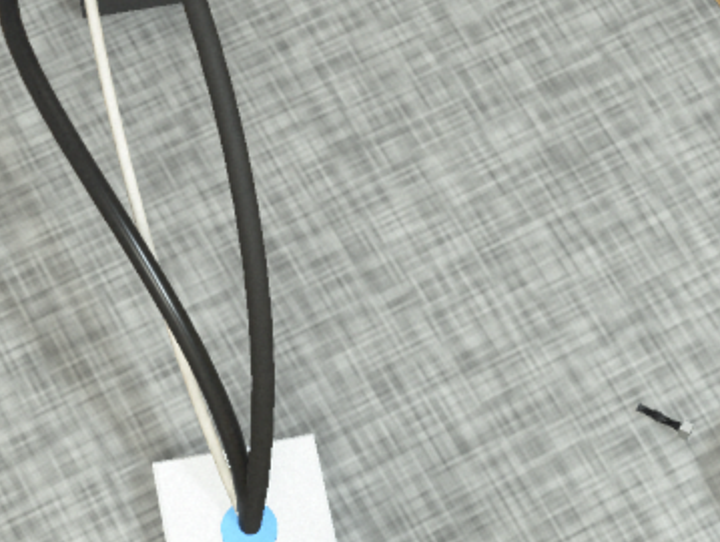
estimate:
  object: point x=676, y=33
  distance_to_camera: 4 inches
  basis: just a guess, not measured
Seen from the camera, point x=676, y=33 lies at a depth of 49 inches.
